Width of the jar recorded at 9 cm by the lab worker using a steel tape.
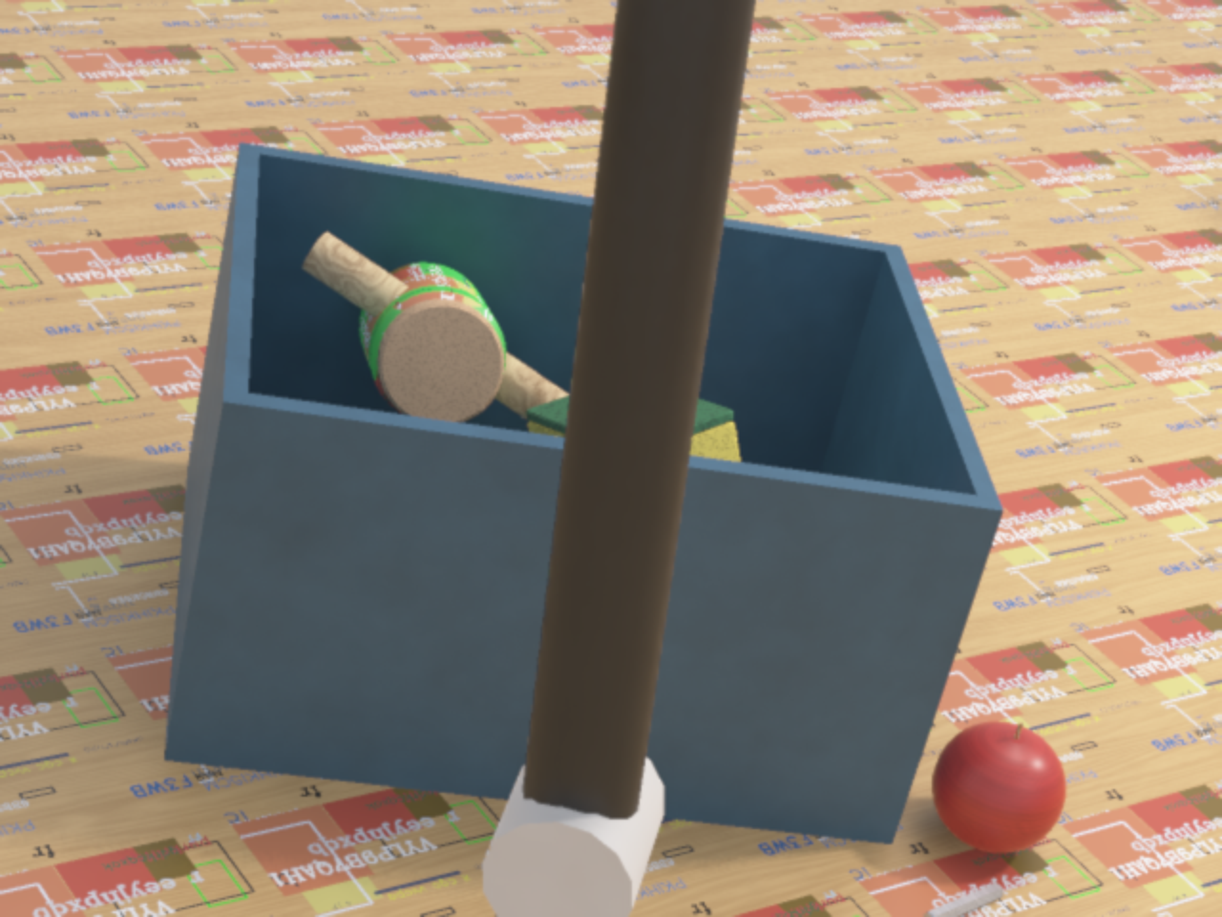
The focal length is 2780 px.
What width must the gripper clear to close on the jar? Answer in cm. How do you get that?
True span = 9.0 cm (from the question)
No estimate is needed, so the answer is 9.0 cm.
